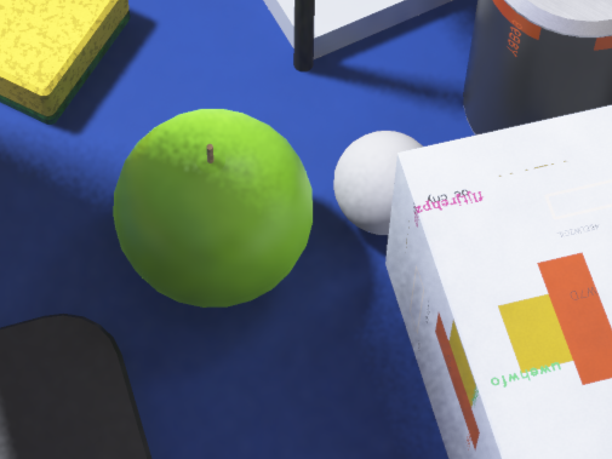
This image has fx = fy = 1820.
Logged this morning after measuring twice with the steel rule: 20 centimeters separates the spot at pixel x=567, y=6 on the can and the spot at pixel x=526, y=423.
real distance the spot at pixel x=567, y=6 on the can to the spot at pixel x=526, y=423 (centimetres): 20
